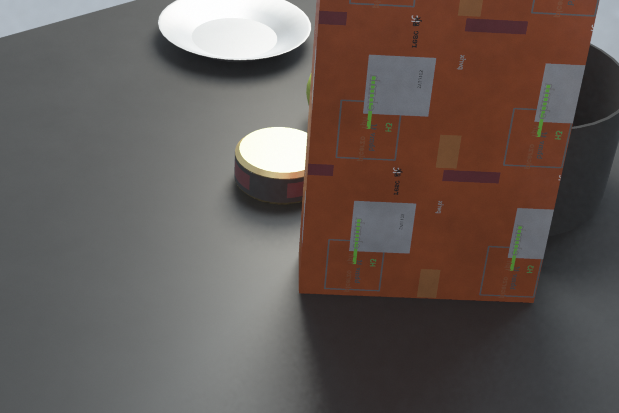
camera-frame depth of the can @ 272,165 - 108.9cm
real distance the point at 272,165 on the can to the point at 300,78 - 22.8cm
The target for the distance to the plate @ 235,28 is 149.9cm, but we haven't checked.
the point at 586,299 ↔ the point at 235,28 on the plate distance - 55.1cm
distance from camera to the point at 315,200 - 94.4cm
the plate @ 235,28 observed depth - 137cm
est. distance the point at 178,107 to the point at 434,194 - 37.9cm
